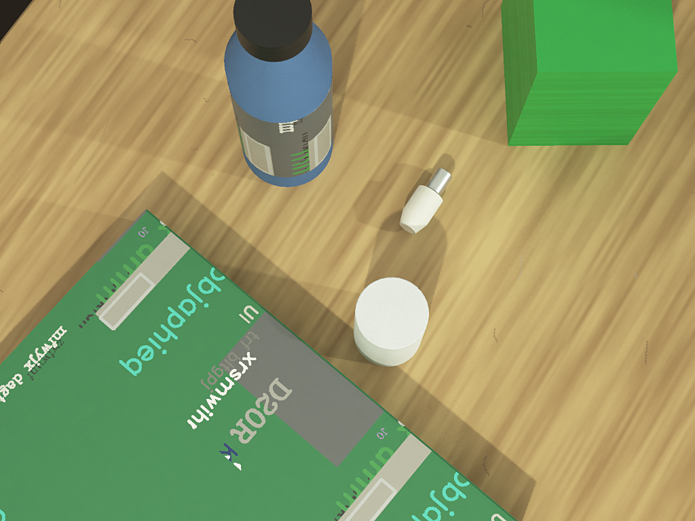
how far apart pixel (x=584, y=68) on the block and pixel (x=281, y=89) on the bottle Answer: 13.1 cm
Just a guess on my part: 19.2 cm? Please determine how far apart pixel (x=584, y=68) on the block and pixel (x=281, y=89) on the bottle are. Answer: 13.1 cm
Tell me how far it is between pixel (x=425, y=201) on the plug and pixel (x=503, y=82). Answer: 8.1 cm
